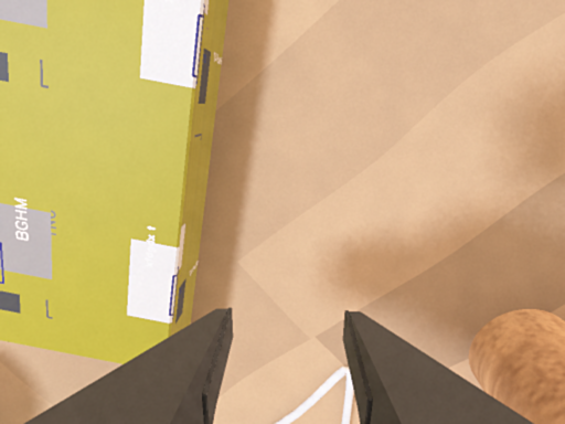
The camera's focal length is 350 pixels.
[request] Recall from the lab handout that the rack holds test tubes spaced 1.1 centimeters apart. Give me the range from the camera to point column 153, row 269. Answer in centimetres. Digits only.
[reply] 13.1
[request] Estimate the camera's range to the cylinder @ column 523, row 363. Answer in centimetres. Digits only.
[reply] 13.8
